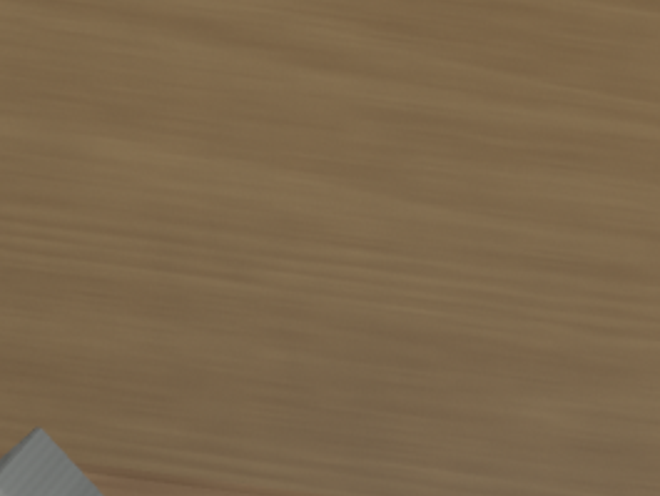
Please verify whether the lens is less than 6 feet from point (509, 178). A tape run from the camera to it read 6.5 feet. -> no
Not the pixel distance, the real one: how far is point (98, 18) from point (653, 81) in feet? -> 0.9 feet
